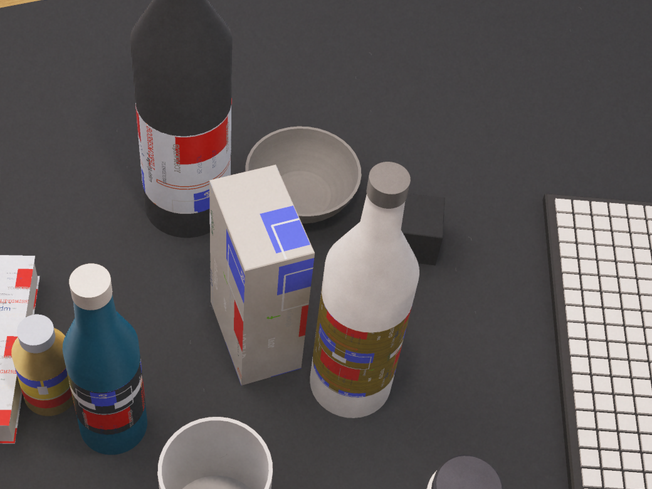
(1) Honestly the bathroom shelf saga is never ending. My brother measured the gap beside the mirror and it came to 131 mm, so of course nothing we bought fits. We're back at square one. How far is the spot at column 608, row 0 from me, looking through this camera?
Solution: Depth: 1396 mm.
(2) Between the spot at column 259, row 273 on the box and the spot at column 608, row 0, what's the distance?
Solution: Just about 714 mm.
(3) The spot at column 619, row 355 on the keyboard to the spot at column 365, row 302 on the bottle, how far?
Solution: Around 319 mm, point to point.
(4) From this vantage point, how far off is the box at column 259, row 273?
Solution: 902 mm from the camera.
